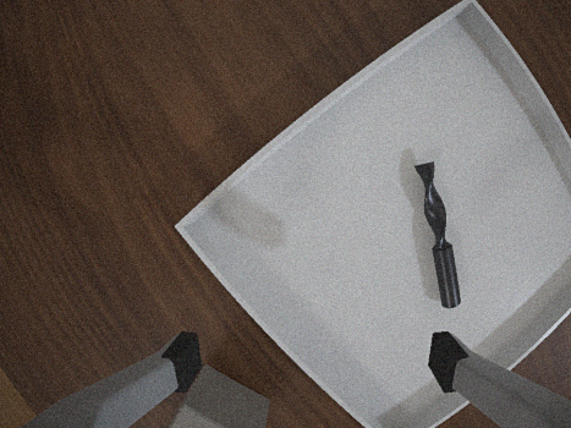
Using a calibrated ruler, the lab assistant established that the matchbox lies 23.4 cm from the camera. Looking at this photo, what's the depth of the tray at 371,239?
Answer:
approximately 18.4 cm
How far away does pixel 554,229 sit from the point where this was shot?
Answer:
approximately 17.4 cm
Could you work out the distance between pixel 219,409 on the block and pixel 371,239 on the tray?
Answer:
approximately 13.4 cm
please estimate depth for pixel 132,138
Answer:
approximately 19.2 cm
